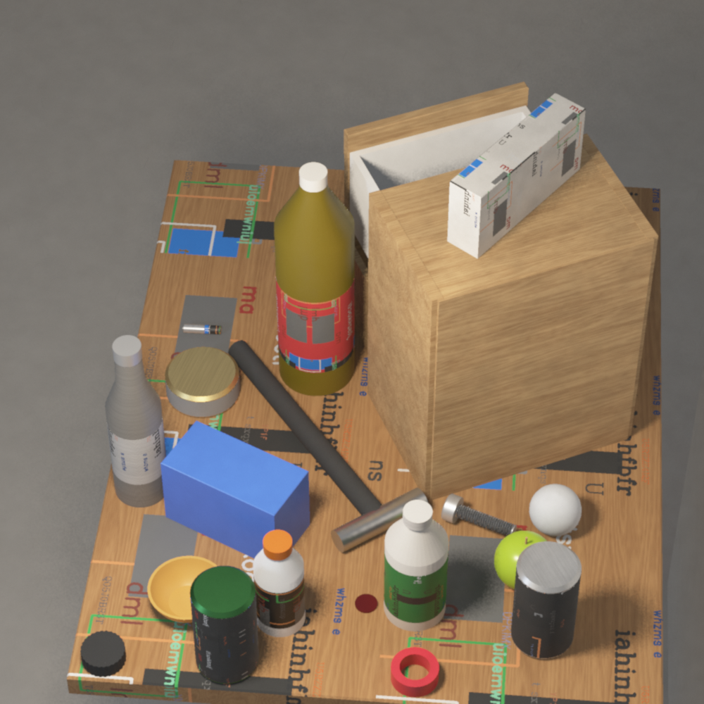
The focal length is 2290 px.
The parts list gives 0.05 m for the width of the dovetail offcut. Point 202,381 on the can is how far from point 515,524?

0.4 m.

